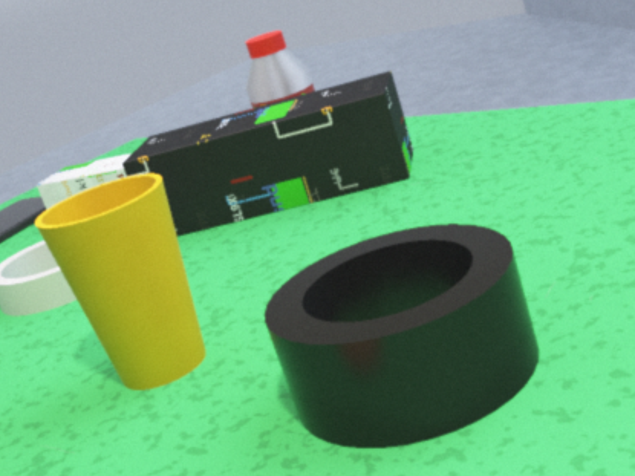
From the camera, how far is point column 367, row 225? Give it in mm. Approx. 647 millimeters
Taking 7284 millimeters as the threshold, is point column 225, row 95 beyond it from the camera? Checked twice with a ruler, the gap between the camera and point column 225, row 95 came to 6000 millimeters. No
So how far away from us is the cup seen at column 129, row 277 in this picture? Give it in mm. Approx. 515 millimeters
